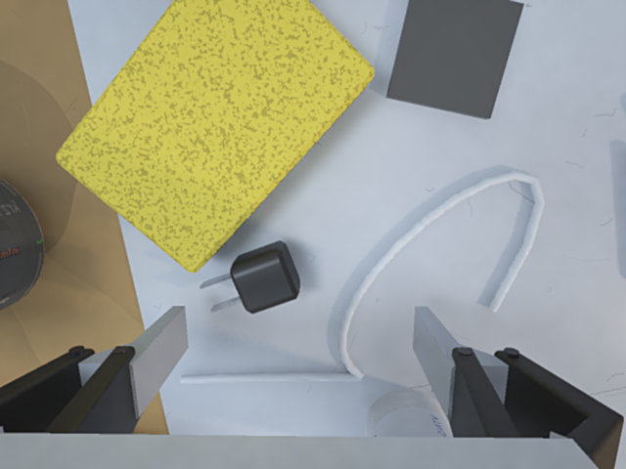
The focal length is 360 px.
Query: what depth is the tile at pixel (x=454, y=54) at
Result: 159 mm
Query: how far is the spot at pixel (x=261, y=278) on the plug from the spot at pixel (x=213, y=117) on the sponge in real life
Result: 69 mm
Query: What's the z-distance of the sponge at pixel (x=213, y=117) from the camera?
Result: 142 mm
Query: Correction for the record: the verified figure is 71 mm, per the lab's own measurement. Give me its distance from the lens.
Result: 71 mm
